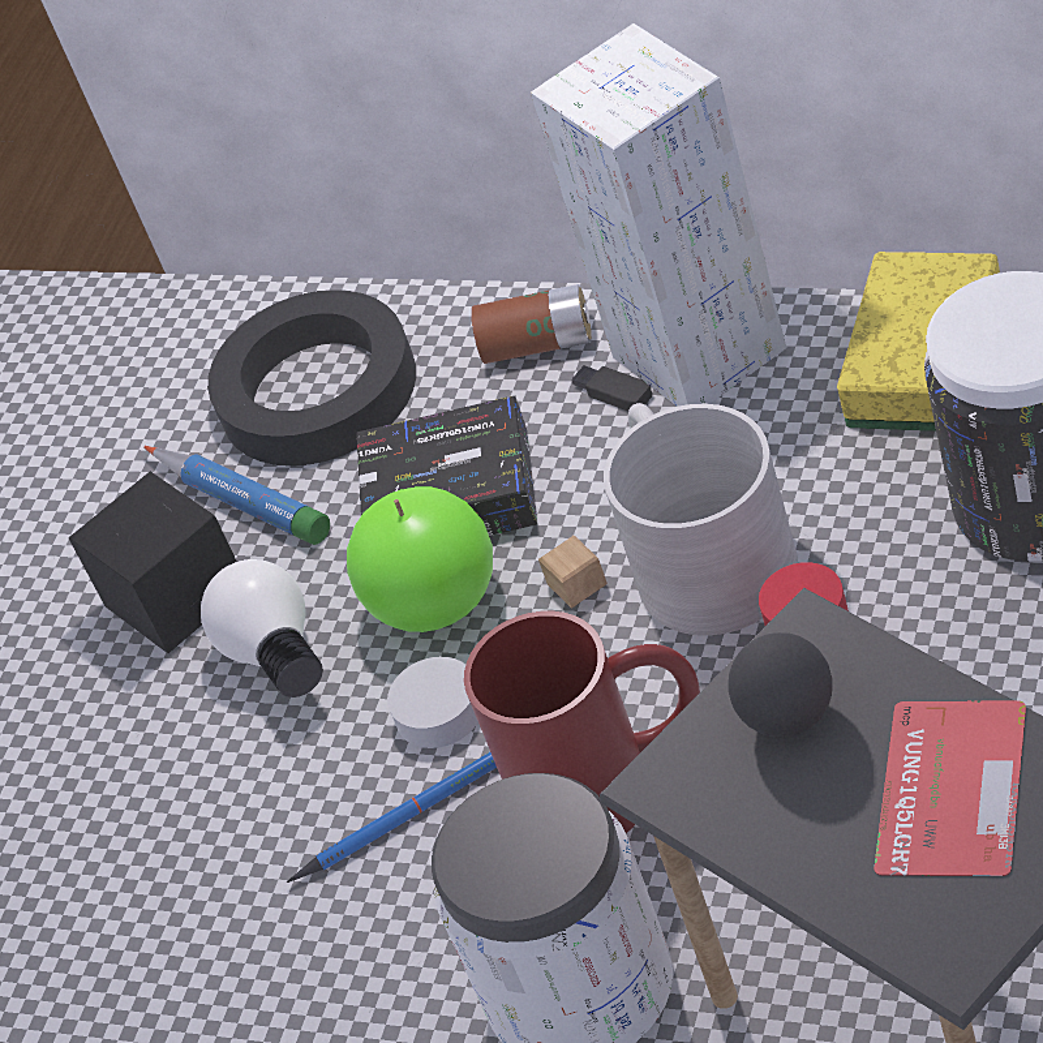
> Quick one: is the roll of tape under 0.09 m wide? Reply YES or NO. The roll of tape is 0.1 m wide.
NO
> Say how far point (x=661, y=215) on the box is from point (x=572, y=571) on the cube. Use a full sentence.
Measured point to point, point (x=661, y=215) on the box and point (x=572, y=571) on the cube are 0.17 m apart.
